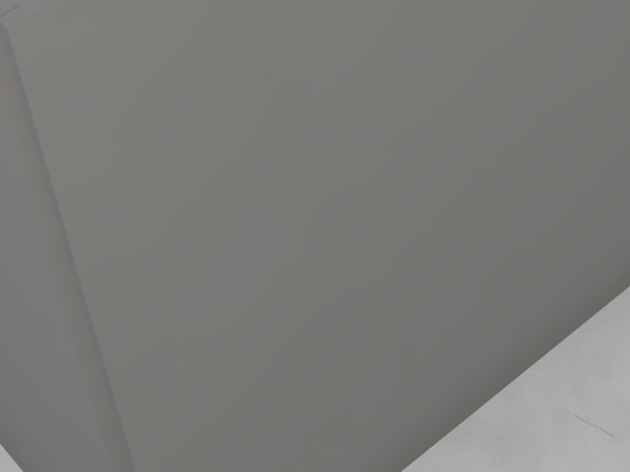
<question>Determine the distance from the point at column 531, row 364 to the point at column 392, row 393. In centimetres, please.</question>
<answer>In the real scene, the point at column 531, row 364 and the point at column 392, row 393 are separated by 10.2 centimetres, point to point.</answer>
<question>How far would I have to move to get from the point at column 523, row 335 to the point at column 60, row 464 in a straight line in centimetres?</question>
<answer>Going straight from the point at column 523, row 335 to the point at column 60, row 464 covers 18.8 centimetres.</answer>
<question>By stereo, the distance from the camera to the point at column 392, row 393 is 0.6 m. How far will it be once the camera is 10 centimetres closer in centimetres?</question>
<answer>Going by the figure you gave, it's 50 centimetres.</answer>
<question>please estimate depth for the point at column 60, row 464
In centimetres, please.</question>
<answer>The point at column 60, row 464 sits 57.7 centimetres from the camera.</answer>
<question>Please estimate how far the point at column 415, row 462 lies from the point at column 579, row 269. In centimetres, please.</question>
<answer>The vector from the point at column 415, row 462 to the point at column 579, row 269 has a length of 9.9 centimetres.</answer>
